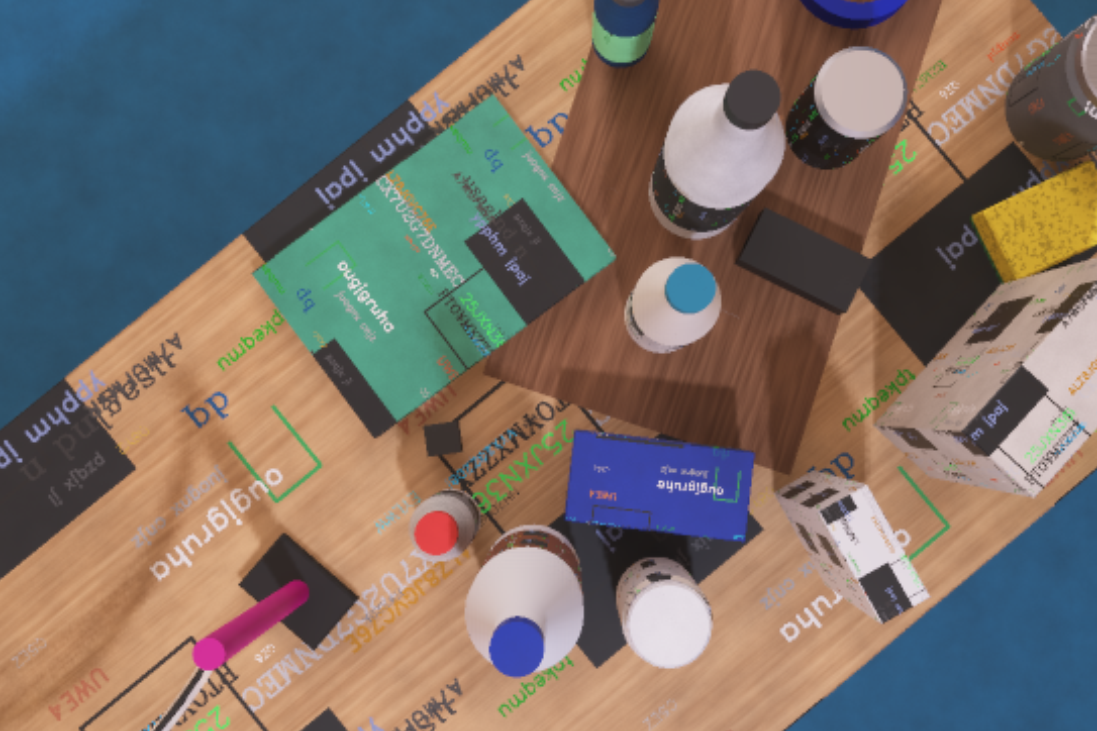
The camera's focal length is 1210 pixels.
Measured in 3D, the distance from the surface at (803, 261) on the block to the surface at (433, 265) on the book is 28.9 cm.
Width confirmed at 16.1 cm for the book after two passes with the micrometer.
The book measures 16.1 cm across.
